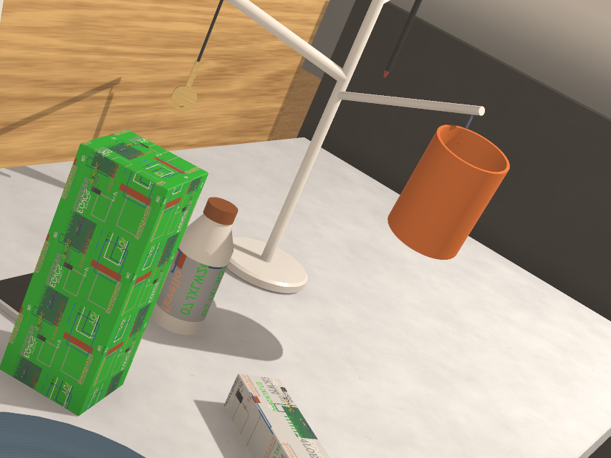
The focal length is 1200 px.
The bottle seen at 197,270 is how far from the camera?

About 111 cm from the camera.

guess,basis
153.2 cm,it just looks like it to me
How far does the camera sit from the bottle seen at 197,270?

111 cm or so.

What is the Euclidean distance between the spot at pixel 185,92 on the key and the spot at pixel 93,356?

Somewhere around 40.7 cm.

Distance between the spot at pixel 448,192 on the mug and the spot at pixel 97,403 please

Looks like 36.6 cm.

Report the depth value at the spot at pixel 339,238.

About 154.1 cm from the camera.

